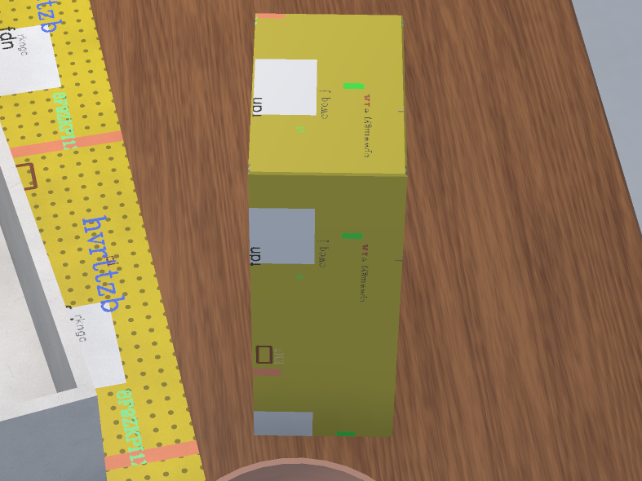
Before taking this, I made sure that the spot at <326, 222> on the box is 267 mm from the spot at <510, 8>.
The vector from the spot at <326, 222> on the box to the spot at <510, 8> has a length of 267 mm.
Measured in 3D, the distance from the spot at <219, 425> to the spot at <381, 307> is 89 mm.
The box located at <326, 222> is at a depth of 633 mm.
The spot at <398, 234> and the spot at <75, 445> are 128 mm apart.
